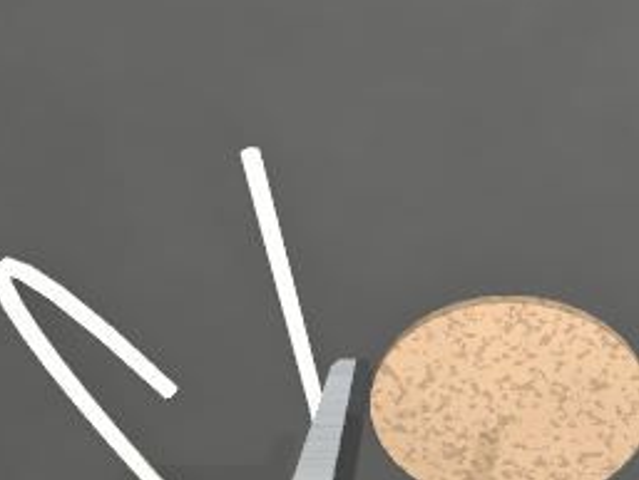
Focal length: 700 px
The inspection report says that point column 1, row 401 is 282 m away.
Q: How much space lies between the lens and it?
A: I think there's been a mix-up: it looks like 282 mm, not 282 m.
